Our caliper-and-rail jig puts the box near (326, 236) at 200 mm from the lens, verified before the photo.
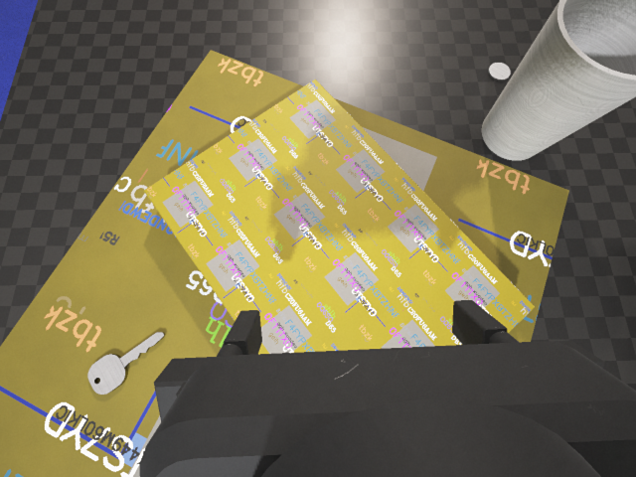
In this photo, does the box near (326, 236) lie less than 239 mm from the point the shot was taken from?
Yes.
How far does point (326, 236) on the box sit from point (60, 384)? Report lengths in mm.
About 202 mm.
